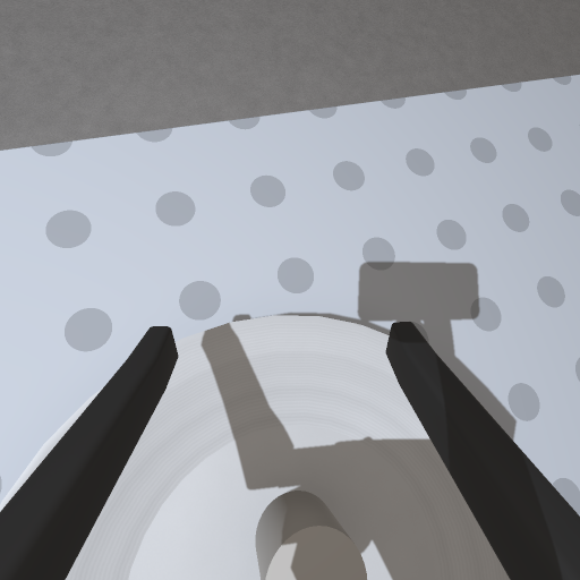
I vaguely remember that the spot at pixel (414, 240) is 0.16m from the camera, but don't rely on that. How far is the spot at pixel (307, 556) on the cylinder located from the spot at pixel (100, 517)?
It comes to 0.091m.
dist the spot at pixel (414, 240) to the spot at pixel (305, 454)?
approx 0.149m
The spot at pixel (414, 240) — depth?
That's 0.214m.
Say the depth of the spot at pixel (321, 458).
0.166m.
